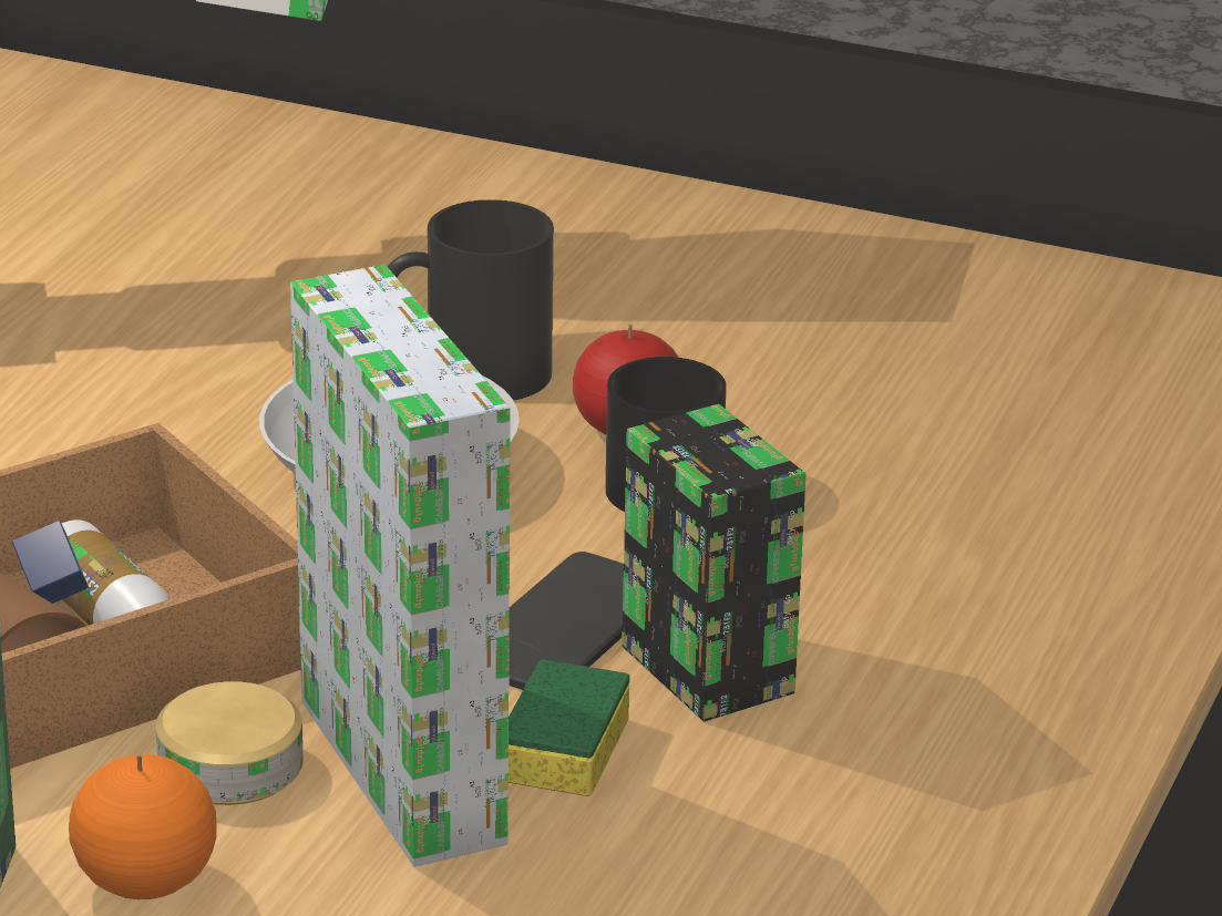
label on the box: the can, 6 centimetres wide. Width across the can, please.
6 centimetres
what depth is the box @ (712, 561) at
158 centimetres
